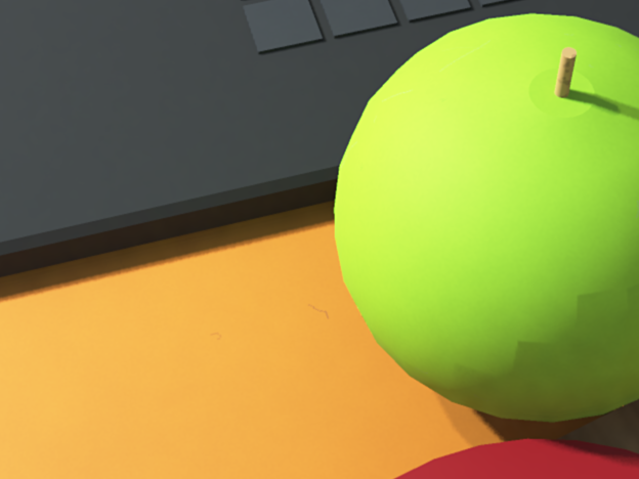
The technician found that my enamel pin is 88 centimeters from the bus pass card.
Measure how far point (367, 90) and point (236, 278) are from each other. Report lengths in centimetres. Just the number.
5.6
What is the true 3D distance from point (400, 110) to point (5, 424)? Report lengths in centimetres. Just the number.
10.9
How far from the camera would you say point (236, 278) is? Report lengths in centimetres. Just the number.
30.7
